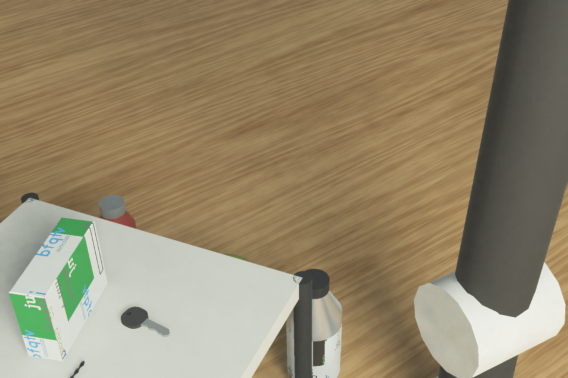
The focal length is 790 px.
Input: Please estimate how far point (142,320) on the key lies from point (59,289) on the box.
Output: 7.9 cm
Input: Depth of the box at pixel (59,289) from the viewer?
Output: 59.2 cm
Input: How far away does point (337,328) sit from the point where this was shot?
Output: 80 cm
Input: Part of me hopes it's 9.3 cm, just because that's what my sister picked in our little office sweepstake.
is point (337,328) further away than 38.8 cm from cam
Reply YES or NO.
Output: YES
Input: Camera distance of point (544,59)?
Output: 49.9 cm
